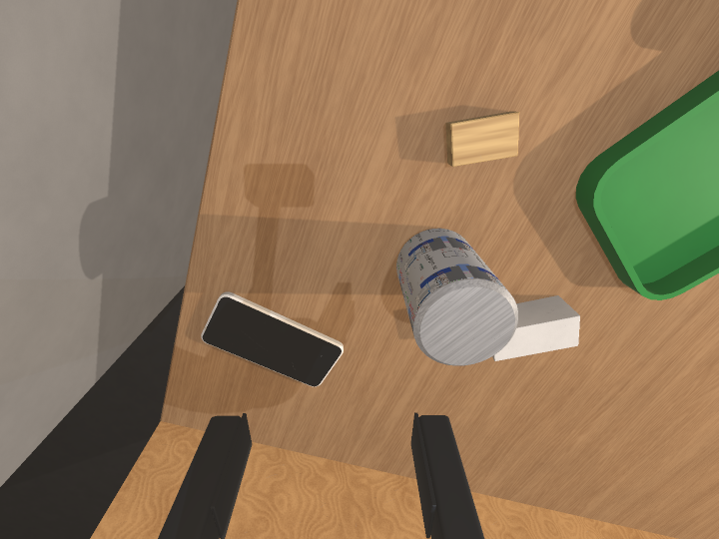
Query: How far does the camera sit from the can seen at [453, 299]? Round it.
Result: Around 23 cm
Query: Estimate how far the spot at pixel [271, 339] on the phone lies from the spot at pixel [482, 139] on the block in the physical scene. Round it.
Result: Around 28 cm
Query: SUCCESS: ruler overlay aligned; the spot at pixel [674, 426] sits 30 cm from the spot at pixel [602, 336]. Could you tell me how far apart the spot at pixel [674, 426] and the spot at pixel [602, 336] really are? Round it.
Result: 30 cm
